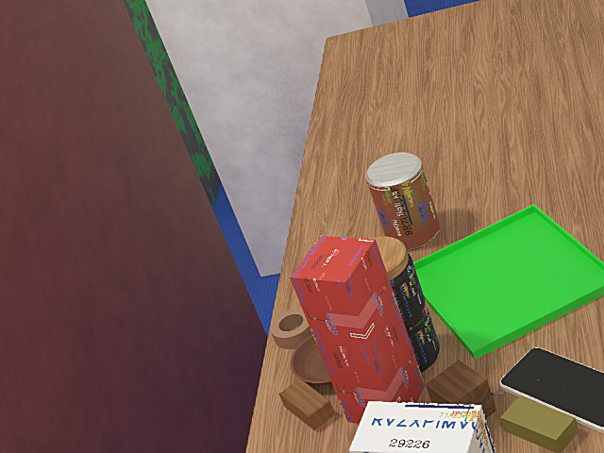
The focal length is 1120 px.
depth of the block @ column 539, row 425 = 111.6cm
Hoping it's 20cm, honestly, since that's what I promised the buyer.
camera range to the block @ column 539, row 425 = 111.6cm
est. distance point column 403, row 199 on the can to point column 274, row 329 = 23.1cm
